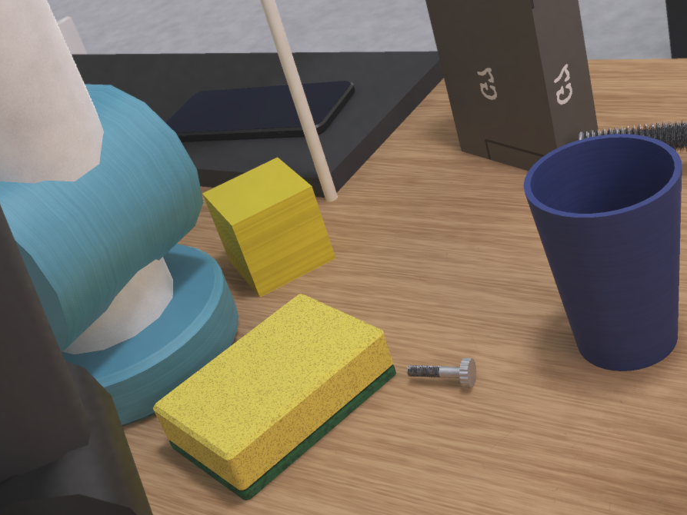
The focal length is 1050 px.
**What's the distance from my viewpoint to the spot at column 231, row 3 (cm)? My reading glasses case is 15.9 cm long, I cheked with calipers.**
389.5

